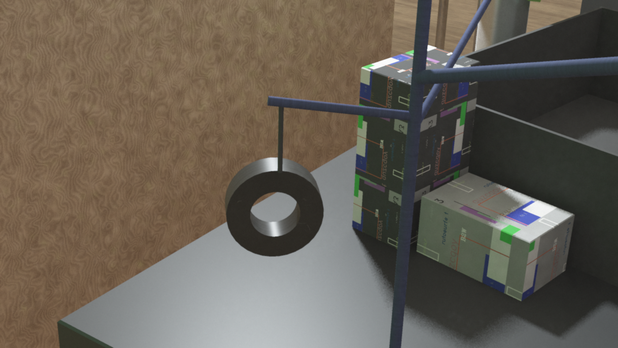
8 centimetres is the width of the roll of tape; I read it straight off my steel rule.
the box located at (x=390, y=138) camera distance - 113 centimetres
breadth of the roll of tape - 8 centimetres
